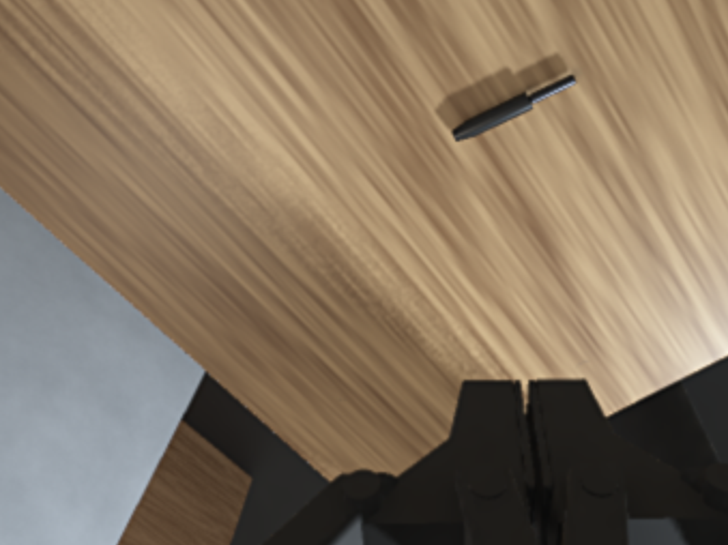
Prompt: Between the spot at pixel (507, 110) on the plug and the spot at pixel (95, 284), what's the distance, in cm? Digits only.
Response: 64.1

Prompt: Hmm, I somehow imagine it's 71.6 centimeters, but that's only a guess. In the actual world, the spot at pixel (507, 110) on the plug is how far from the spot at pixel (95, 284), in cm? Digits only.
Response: 64.1

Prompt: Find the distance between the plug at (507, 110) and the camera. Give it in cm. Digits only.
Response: 24.2

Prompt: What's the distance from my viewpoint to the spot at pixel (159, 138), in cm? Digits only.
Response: 27.2

